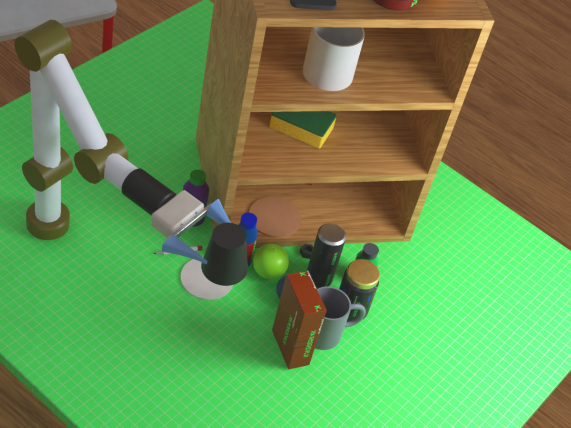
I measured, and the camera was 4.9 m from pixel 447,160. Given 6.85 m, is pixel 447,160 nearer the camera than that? Yes
